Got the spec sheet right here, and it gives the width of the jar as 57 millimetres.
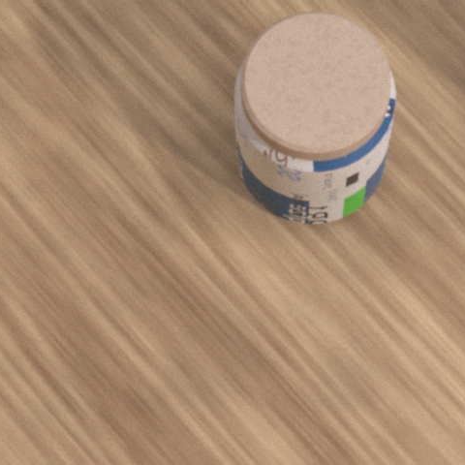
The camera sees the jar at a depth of 780 millimetres.
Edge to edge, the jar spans 57 millimetres.
